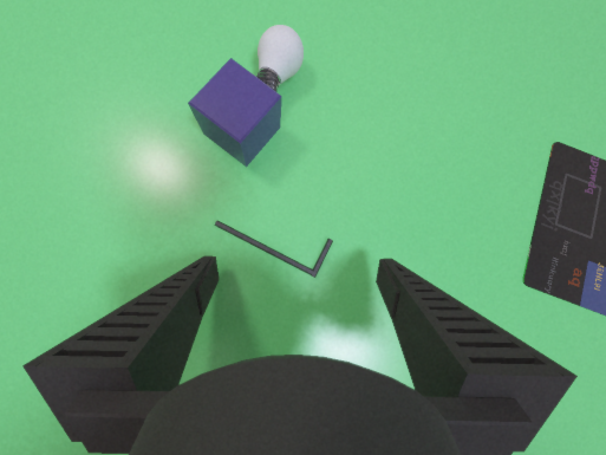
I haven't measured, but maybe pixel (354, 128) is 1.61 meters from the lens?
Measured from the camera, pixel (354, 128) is 0.149 meters away.
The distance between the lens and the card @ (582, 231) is 0.154 meters.
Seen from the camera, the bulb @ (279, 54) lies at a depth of 0.129 meters.
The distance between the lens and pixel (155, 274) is 0.126 meters.
